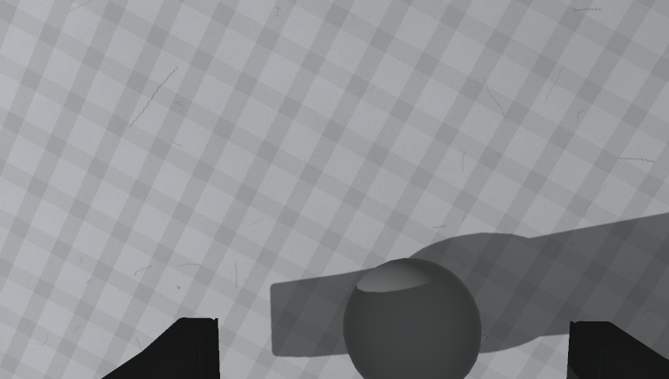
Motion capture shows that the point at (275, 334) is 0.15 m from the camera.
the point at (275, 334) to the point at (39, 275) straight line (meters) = 0.072
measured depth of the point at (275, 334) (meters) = 0.15
